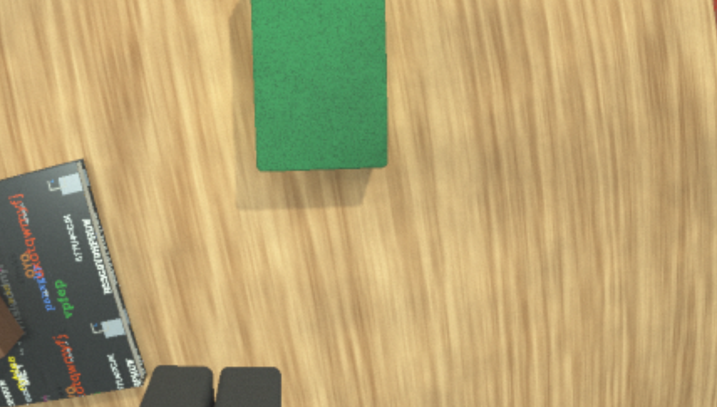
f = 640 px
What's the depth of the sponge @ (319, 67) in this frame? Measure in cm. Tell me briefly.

32.5 cm from the camera.

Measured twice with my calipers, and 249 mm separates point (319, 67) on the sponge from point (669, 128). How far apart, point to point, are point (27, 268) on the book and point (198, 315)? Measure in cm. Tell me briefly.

I get 10.9 cm.

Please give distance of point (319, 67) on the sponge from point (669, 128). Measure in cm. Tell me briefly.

24.9 cm, as you mentioned.

